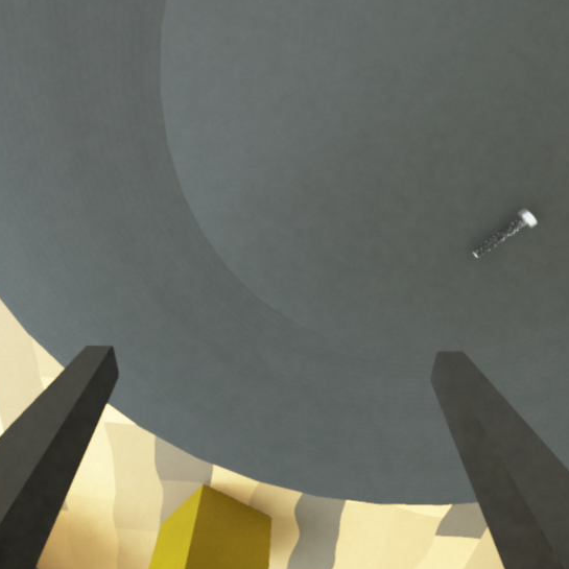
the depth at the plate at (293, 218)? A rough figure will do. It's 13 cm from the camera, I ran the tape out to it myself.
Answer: 13 cm.
